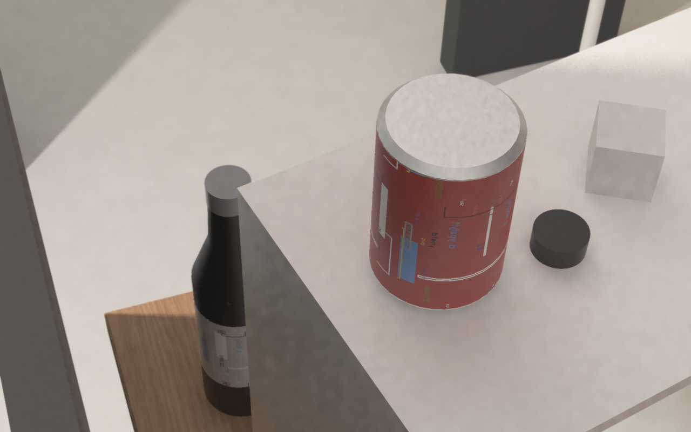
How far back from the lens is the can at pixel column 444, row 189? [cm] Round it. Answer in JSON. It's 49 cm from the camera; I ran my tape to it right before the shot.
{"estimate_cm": 49}
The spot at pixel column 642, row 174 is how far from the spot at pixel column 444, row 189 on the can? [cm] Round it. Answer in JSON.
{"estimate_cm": 14}
